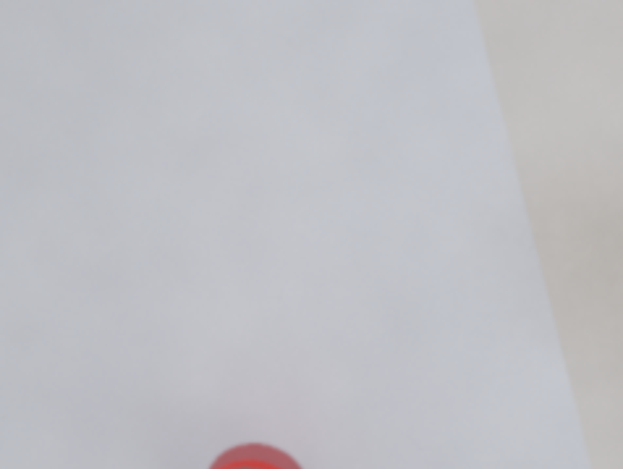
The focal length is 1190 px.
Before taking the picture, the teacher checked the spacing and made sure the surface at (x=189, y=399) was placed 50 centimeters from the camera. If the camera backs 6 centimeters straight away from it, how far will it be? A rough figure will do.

56 centimeters

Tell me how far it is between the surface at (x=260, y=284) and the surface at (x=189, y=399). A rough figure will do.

6 centimeters

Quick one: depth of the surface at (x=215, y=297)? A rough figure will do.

48 centimeters

